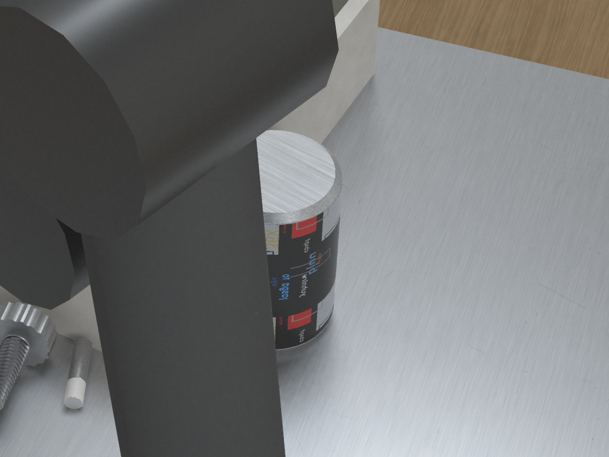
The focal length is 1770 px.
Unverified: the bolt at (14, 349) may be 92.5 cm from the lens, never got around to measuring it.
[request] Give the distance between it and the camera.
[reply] approx. 97.5 cm
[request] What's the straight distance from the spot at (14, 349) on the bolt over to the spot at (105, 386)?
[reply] approx. 5.6 cm
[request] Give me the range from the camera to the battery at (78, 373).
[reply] approx. 98.5 cm
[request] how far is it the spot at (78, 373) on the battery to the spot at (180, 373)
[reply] approx. 48.6 cm
